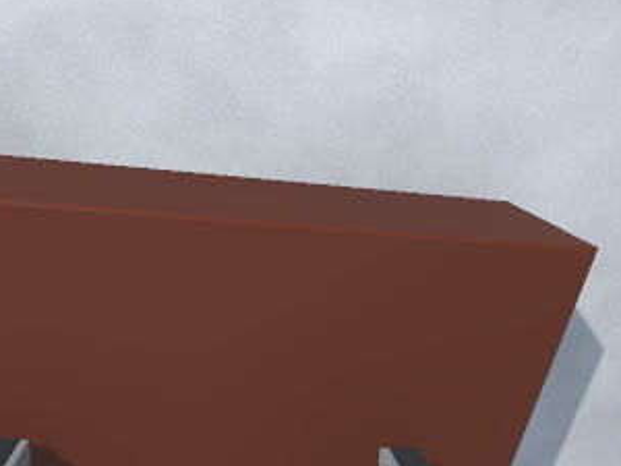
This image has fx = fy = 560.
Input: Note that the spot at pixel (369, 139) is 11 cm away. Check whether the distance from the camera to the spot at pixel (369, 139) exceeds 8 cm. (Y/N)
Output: Y
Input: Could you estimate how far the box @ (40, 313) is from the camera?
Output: 8 cm
